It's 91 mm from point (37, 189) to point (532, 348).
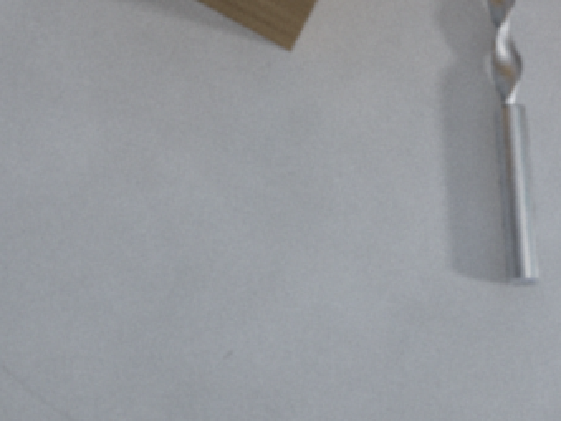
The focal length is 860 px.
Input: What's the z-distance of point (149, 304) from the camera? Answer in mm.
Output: about 141 mm
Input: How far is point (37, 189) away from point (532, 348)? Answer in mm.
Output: 91 mm
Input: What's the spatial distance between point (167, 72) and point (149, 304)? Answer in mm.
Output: about 41 mm
